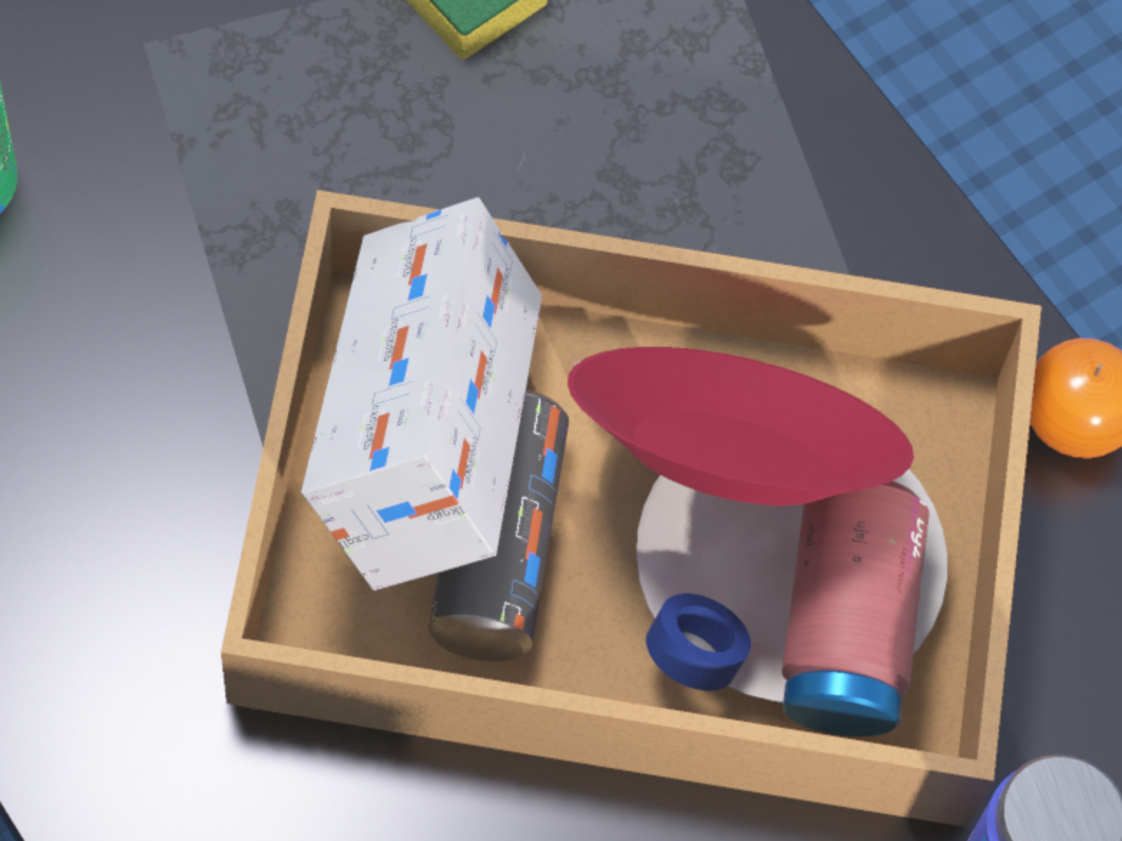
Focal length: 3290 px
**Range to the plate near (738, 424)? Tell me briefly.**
Depth: 168 cm.

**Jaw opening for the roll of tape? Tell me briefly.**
roughly 5 cm

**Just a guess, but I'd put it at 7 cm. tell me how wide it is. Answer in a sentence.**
It's about 5 cm across.

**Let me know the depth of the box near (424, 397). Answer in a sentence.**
The camera is 159 cm from the box near (424, 397).

